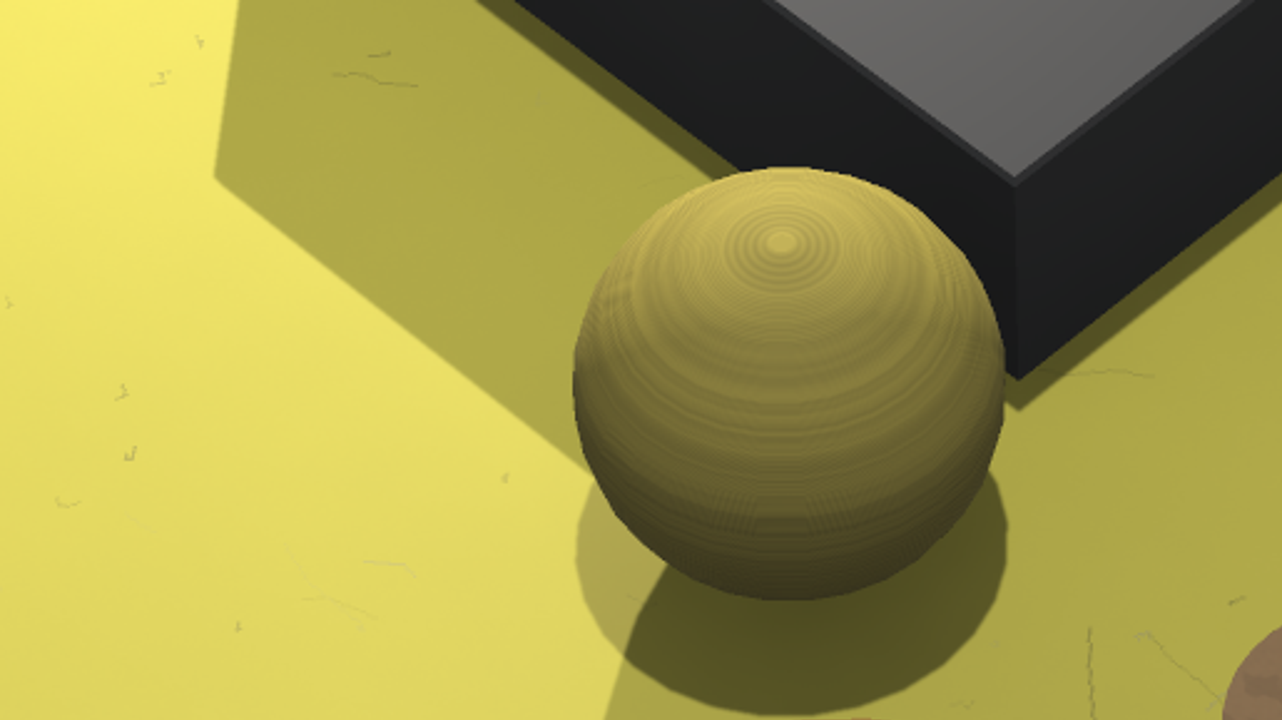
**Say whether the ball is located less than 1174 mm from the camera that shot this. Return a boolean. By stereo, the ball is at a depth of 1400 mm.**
false

